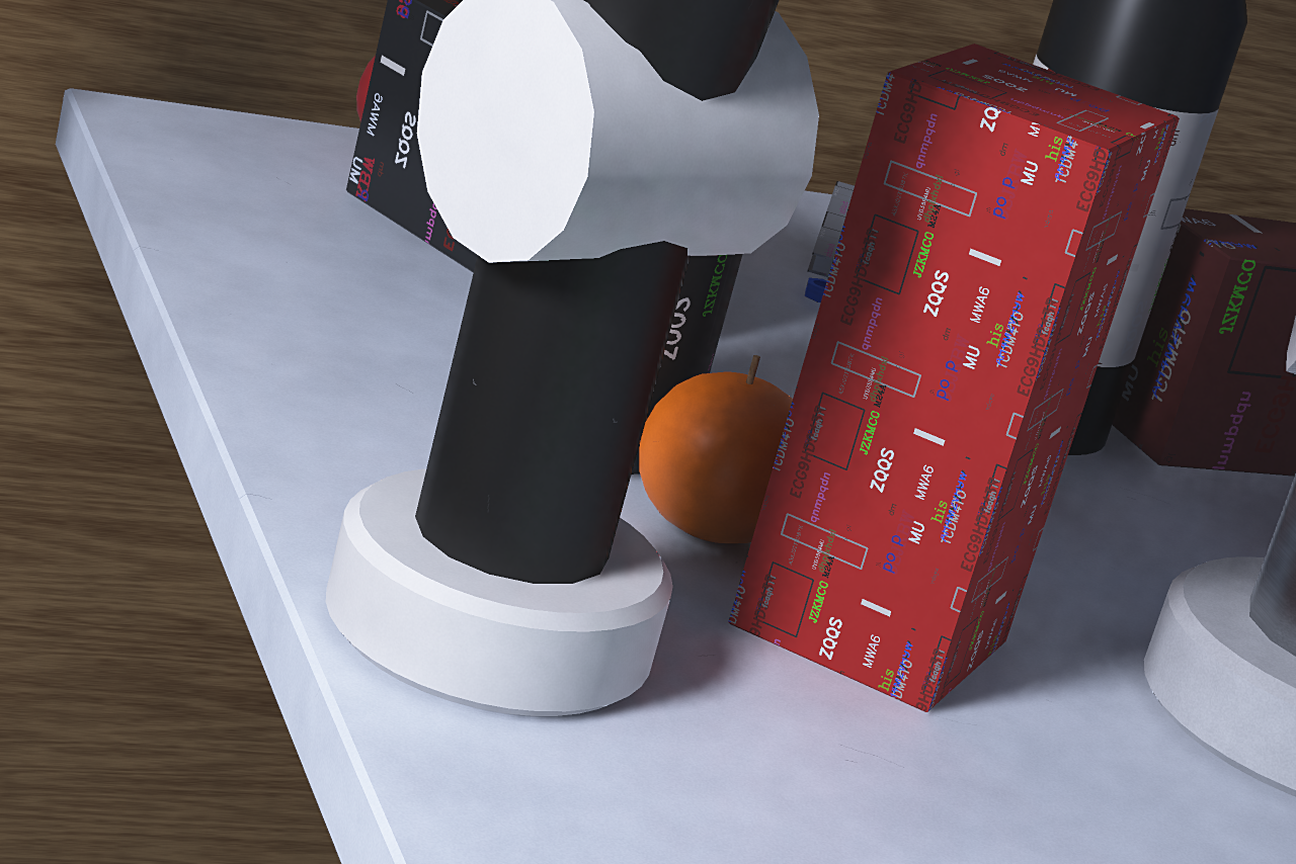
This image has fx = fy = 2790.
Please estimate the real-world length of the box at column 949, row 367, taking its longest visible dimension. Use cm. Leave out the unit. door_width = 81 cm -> 20.5
